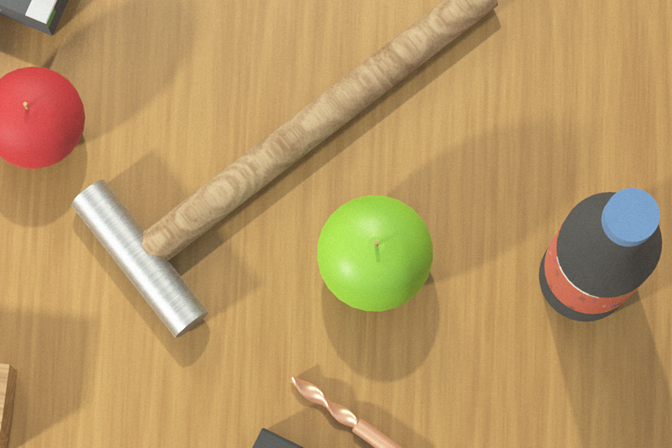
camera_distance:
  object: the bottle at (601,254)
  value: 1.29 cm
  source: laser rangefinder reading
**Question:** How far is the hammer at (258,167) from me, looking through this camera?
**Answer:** 1.45 m, roughly.

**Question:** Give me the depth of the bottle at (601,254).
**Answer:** 1.29 cm can't be right. It looks like about 1.29 m.

